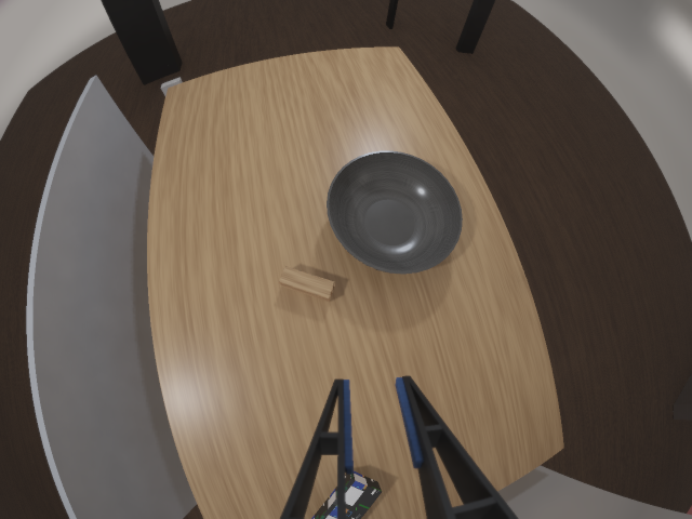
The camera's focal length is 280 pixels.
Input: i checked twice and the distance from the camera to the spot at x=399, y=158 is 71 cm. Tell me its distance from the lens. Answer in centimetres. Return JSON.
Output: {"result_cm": 71}
